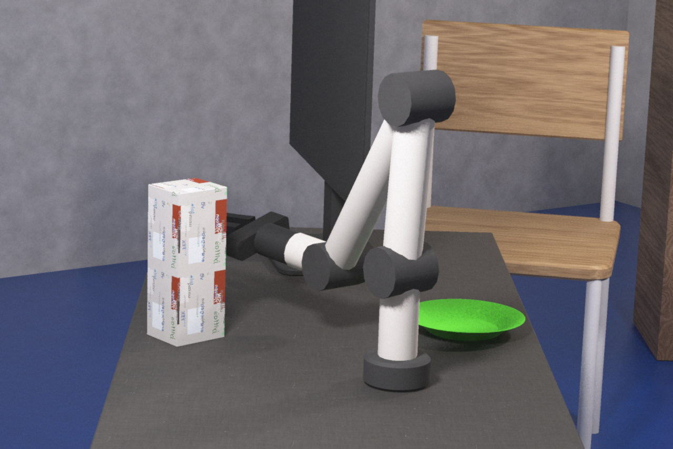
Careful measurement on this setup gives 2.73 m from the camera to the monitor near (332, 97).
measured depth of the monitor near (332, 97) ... 2.73 m
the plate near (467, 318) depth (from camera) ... 2.52 m
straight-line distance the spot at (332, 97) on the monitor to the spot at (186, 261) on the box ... 0.49 m
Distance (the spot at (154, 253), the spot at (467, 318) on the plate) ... 0.45 m
